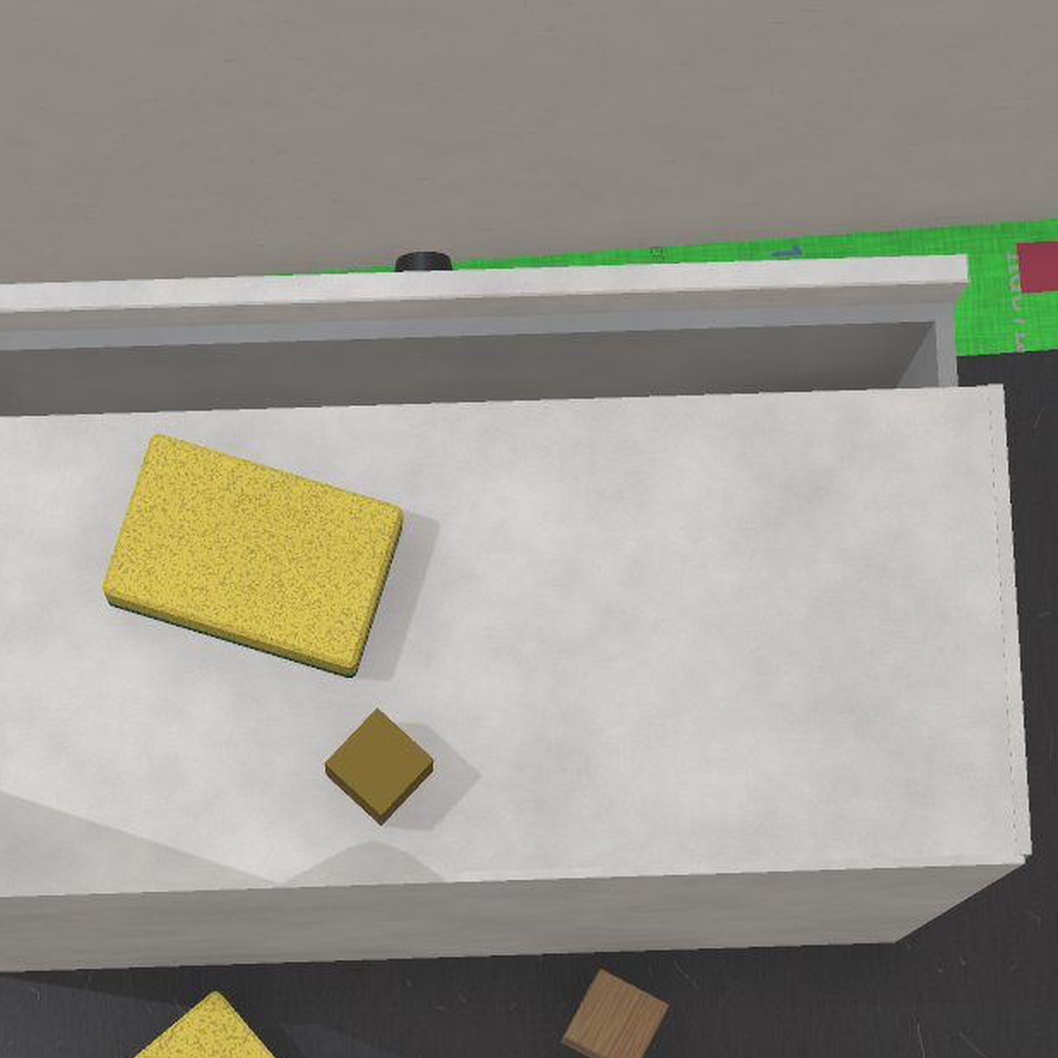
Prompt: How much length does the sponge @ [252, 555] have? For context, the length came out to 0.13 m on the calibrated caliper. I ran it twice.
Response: The stated value is 0.13 m.

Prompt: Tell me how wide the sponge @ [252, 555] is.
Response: 0.088 m

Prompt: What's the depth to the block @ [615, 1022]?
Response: The camera is 1.776 m from the block @ [615, 1022].

